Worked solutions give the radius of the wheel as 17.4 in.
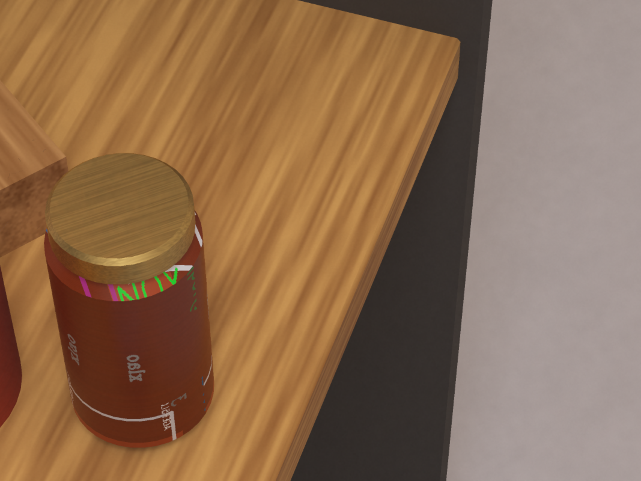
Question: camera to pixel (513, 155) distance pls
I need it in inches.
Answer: About 70.8 in.

